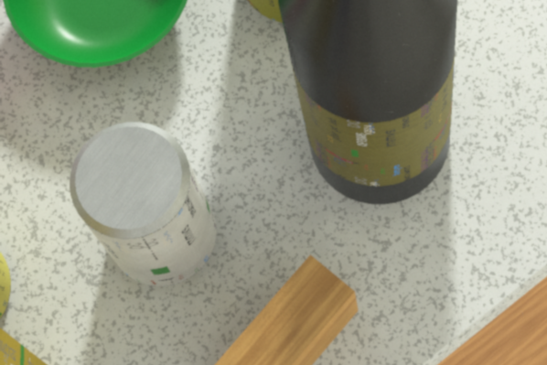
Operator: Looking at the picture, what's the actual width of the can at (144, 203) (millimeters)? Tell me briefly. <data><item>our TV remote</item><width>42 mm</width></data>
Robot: Something like 63 mm.
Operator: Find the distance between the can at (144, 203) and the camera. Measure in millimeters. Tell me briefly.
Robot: 828 mm or so.
